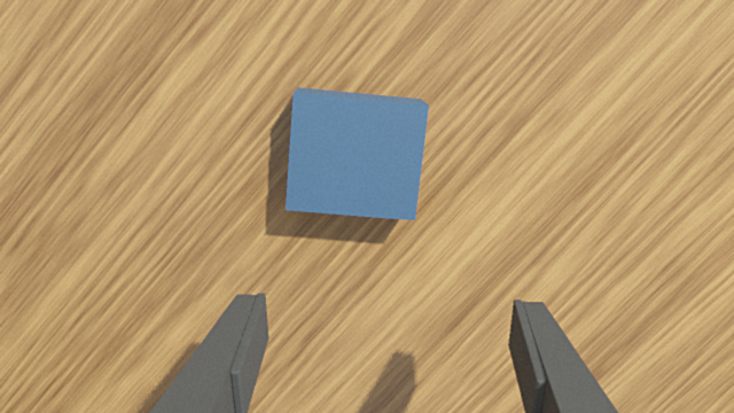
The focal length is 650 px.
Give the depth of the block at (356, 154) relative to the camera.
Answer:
Close to 19.5 cm.
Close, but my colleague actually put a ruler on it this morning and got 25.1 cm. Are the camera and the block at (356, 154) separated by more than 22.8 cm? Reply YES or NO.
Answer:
YES
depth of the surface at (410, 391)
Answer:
The camera is 30.6 cm from the surface at (410, 391).
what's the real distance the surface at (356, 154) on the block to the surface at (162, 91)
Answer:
I get 8.5 cm.
